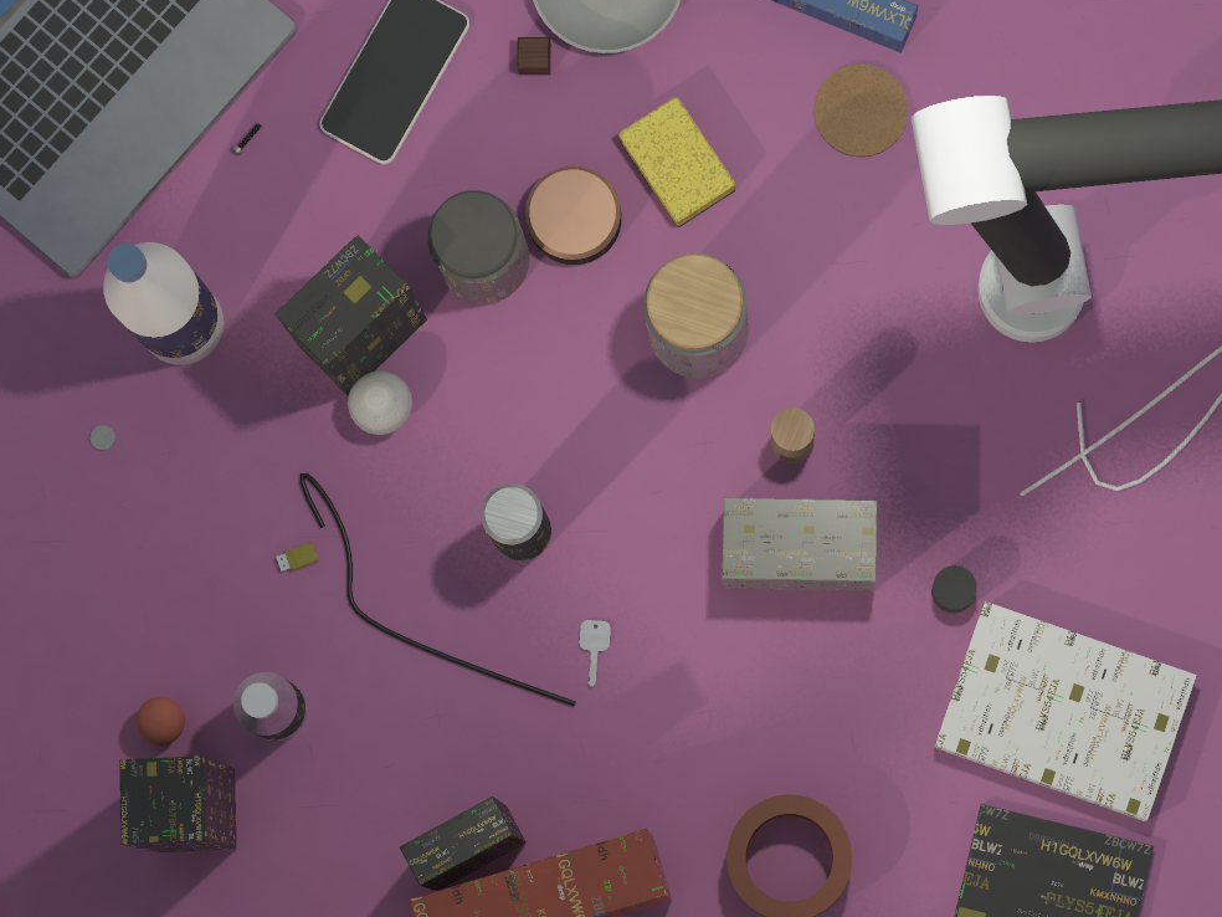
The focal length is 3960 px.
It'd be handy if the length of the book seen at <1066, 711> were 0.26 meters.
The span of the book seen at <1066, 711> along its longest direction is 0.2 meters.
